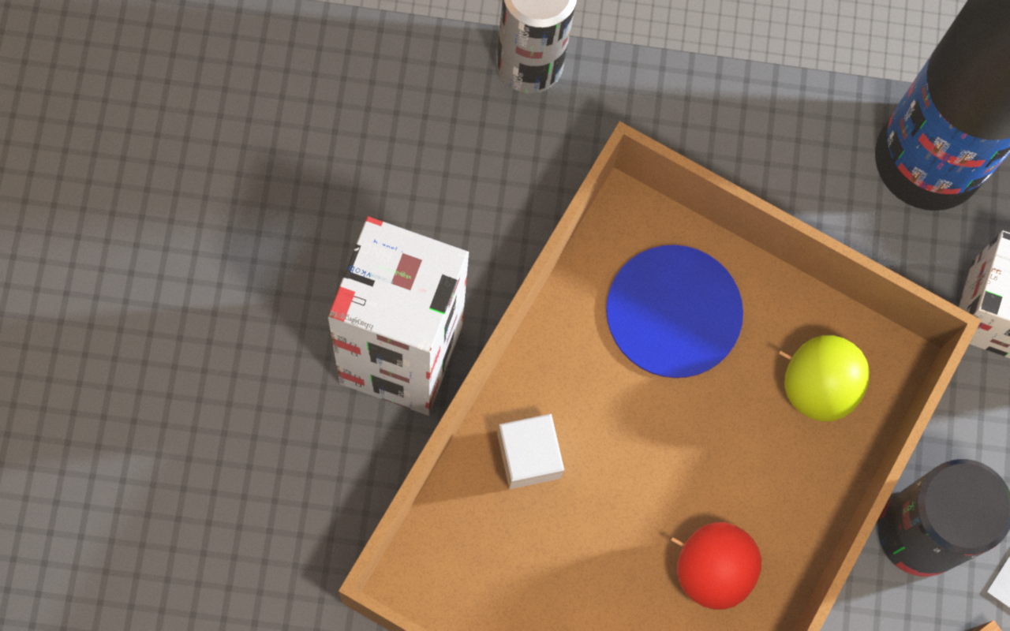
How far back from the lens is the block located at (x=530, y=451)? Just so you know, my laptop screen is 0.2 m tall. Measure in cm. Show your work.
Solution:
Real span: about 4.1 cm
Edges: (503, 457), (557, 445)
Span in pixels = sqrt((557 - 503)^2 + (457 - 445)^2) = 55 px
Focal length: about 1870 px
Depth = focal length * real span / span in pixels = 1870 * 4.1 / 55 = 139.4 cm
